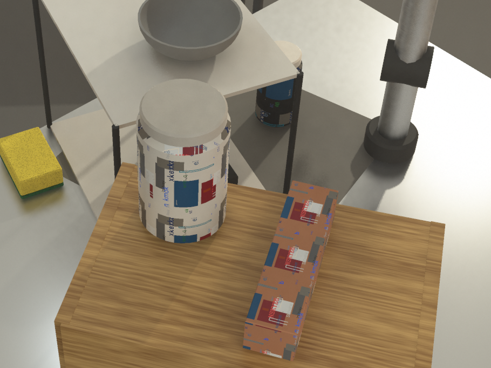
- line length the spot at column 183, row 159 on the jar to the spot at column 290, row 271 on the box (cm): 14
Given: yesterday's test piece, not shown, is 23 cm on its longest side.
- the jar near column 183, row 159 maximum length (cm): 16
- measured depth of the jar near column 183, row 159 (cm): 88
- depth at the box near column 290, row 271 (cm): 89
